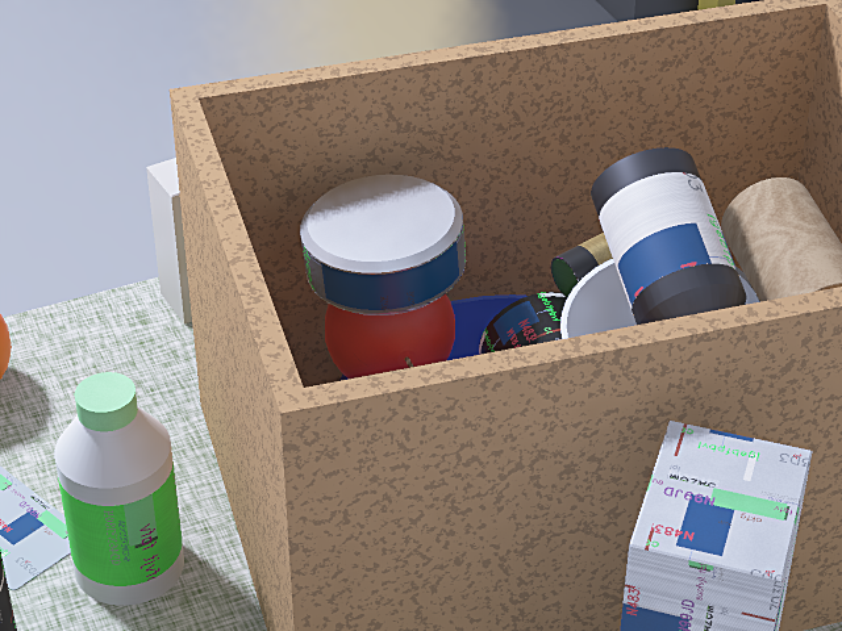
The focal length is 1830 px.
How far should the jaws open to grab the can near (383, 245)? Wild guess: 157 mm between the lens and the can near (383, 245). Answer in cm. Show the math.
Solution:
Depth ≈ 94.2 cm
Opposite edges: (303, 251), (463, 239)
Apparent span = √((463 − 303)² + (251 − 239)²) = 160 px
Physical span = depth × apparent span / focal length = 94.2 × 160 / 1830 = 8.2 cm
